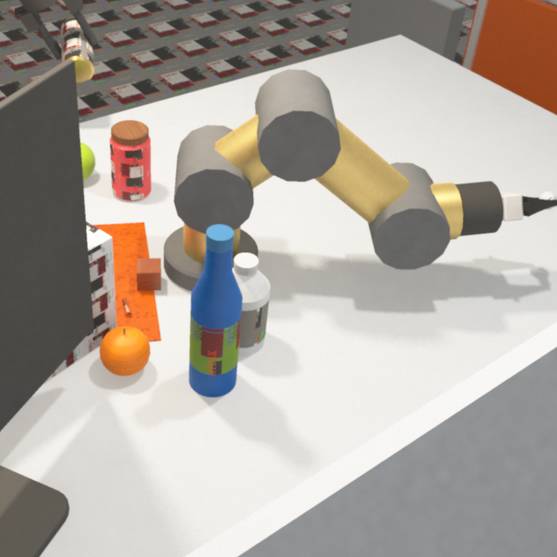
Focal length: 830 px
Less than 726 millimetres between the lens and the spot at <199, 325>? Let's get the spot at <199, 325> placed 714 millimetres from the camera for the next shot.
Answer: no
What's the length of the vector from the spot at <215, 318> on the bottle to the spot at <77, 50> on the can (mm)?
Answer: approximately 681 millimetres
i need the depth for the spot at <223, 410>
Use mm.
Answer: approximately 1009 millimetres
